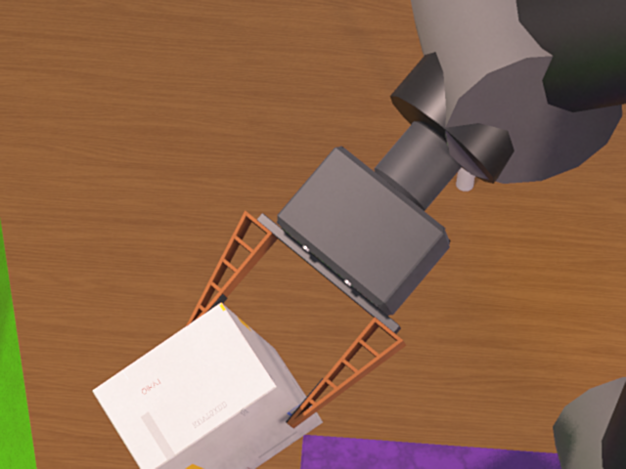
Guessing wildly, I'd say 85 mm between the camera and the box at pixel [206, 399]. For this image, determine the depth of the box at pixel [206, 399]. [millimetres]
1003 mm
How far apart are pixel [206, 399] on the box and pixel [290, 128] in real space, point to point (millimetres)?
1966 mm
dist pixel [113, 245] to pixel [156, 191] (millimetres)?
132 mm
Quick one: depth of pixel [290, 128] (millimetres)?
2951 mm
